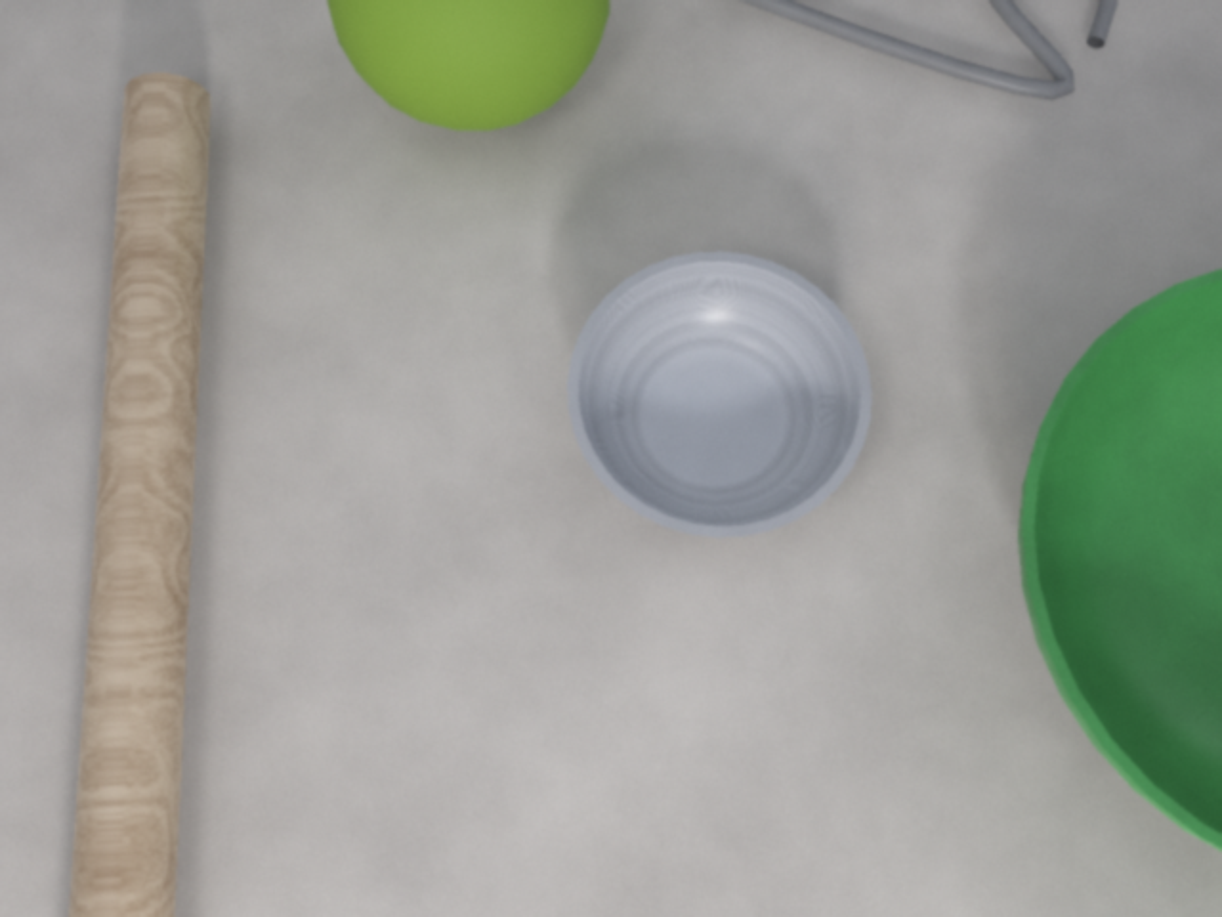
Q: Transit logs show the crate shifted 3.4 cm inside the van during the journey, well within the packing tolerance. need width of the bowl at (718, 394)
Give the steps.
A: Depth: about 36.0 cm
Edges: (568, 394), (871, 394)
Apparent span = 871 - 568 = 303 px
Focal length: about 1330 px
True span = depth * apparent span / focal length = 36.0 * 303 / 1330 = 8.2 cm
